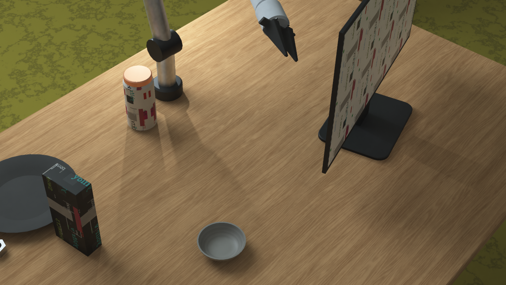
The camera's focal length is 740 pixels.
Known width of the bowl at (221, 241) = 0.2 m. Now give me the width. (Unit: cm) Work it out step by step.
Real span ≈ 20.0 cm (given)
There's nothing to calculate: the width is 20.0 cm.
